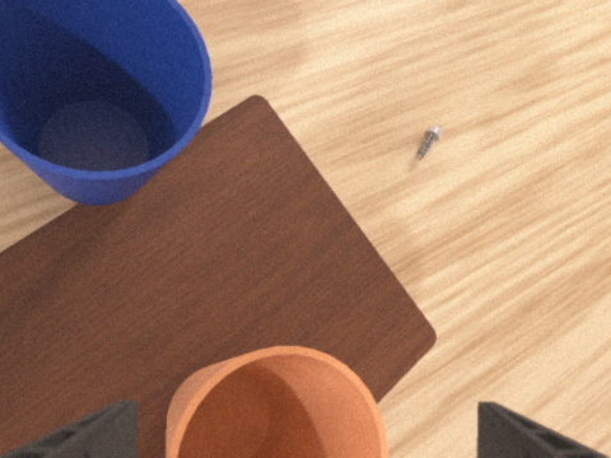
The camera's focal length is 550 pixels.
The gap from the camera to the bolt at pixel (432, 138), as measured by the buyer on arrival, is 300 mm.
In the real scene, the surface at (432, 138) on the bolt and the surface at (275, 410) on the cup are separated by 165 mm, point to point.
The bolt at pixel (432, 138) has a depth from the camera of 300 mm.
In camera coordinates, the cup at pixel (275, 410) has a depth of 241 mm.
